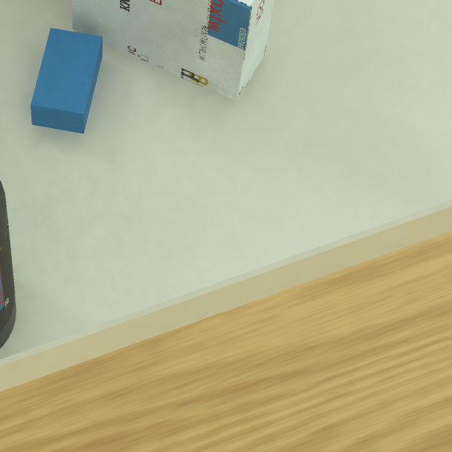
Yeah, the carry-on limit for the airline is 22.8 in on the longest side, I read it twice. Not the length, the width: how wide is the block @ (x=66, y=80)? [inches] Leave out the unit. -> 1
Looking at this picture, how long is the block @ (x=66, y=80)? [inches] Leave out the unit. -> 1.7
